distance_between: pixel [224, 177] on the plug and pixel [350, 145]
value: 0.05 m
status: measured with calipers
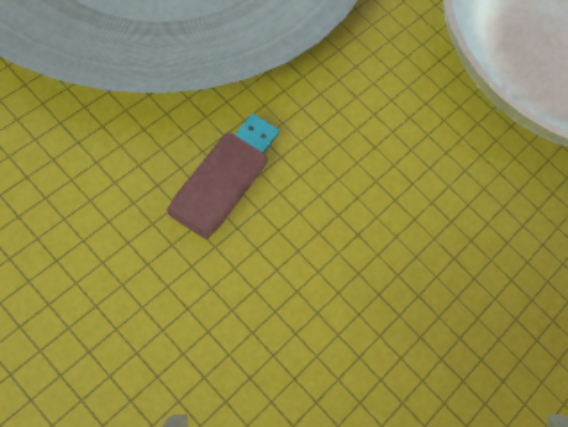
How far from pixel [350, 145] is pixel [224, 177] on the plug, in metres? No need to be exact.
0.05 m
